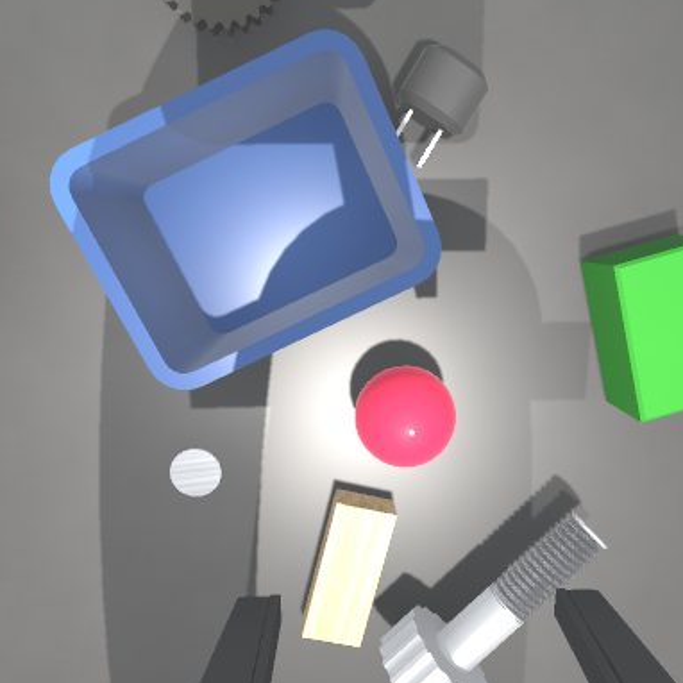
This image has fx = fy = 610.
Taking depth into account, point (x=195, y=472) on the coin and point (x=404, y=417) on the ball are 0.1 metres apart.
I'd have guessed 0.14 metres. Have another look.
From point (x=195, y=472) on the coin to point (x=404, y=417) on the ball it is 0.1 metres.
